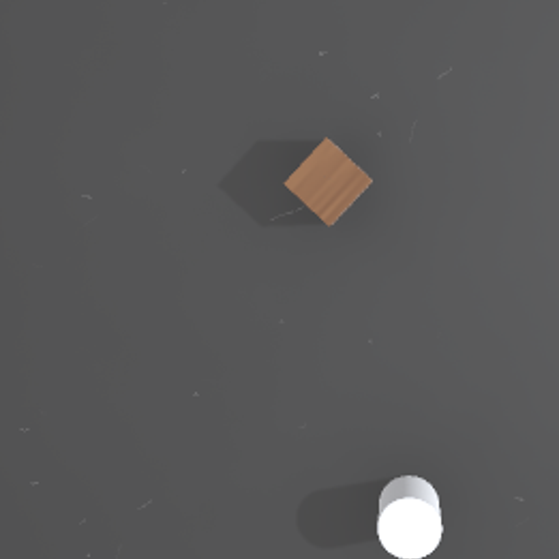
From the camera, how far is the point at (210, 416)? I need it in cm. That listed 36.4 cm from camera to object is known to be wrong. 34.5 cm.
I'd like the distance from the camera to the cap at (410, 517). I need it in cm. 31.4 cm.
